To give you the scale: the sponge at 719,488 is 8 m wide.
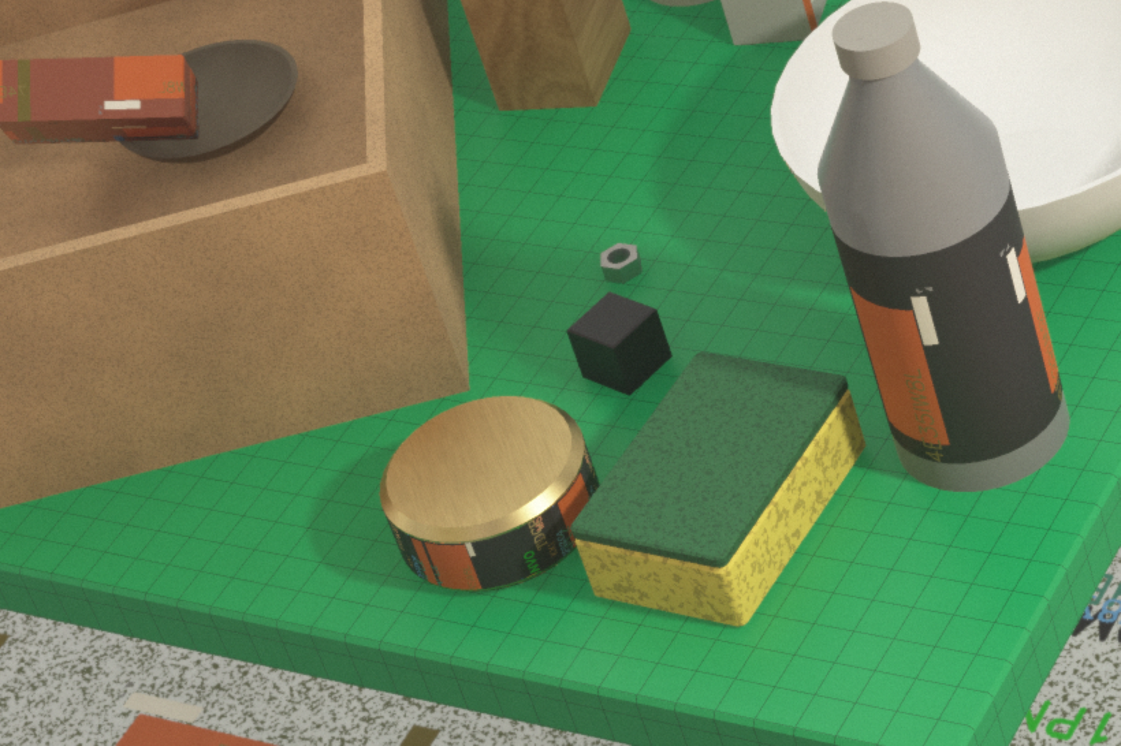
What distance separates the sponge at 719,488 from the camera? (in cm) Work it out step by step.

8 m can't be right, so I'll go by the picture.
Physical size ~ 7.7 cm
Edges: (640, 432), (801, 540)
Apparent size = sqrt((801 - 640)**2 + (540 - 432)**2) = 194 px
Focal length ~ 3700 px
Distance from the camera = focal length * physical size / apparent size = 3700 * 7.7 / 194 = 146.9 cm
